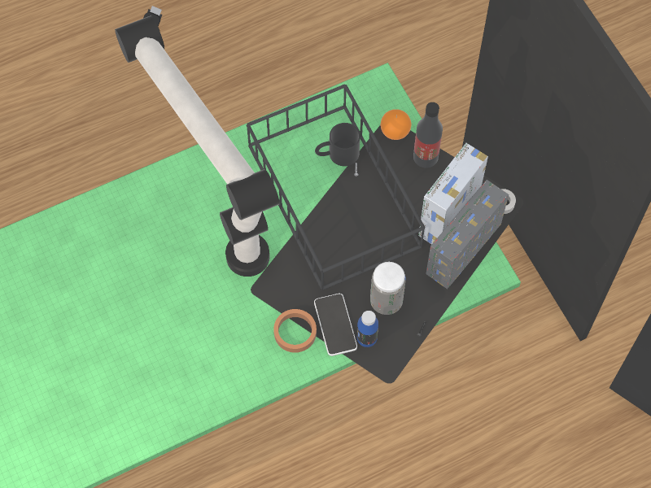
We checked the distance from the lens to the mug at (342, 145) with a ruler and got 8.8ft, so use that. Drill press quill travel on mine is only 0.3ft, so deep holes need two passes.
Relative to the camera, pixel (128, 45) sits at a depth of 7.8ft.
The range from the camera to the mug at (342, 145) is 8.8ft.
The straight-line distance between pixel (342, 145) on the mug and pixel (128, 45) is 1.6ft.
